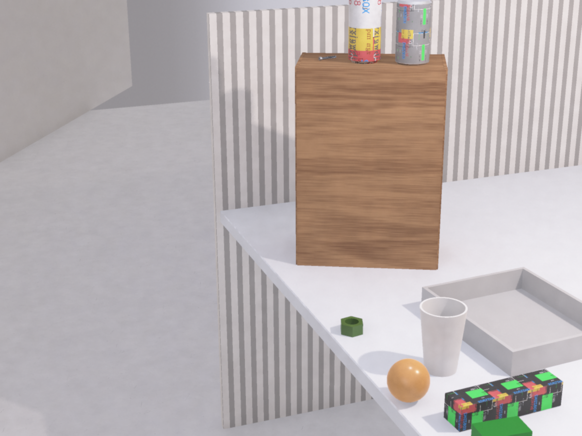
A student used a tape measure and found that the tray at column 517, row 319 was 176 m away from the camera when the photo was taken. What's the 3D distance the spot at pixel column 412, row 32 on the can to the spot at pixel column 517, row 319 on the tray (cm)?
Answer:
Approx. 57 centimeters.
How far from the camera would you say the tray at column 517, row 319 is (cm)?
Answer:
Roughly 176 centimeters. The 176 m figure must have the wrong number or unit.
